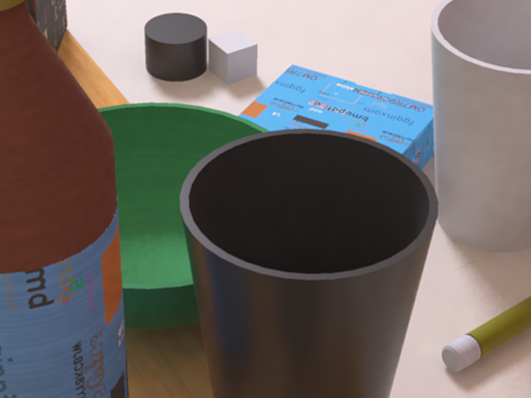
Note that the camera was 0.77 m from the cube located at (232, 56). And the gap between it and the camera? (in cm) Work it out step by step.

Depth ≈ 77.0 cm (your figure)
So the depth is 77.0 cm.
